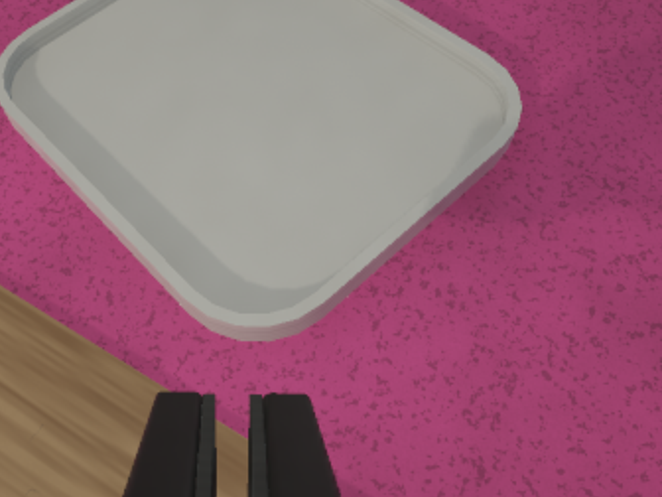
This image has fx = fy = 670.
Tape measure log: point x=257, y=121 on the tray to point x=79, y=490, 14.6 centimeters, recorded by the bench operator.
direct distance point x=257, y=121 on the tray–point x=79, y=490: 14.6 centimeters
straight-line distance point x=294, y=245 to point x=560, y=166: 10.1 centimeters
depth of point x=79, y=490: 18.7 centimeters
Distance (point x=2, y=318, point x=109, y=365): 4.2 centimeters
